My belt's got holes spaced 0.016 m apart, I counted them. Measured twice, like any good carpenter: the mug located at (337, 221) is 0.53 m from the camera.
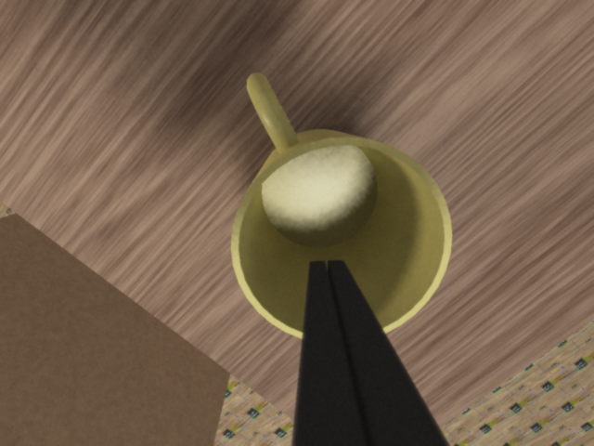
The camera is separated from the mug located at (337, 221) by 0.53 m.
